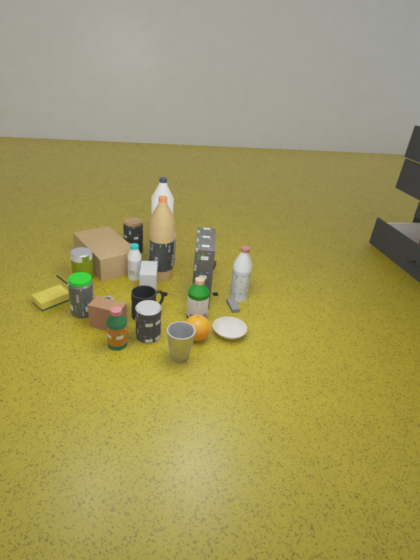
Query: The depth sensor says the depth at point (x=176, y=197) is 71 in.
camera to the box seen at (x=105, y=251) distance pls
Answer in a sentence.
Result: The box seen at (x=105, y=251) sits 44.5 in from the camera.
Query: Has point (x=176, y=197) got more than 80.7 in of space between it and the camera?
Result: Nope
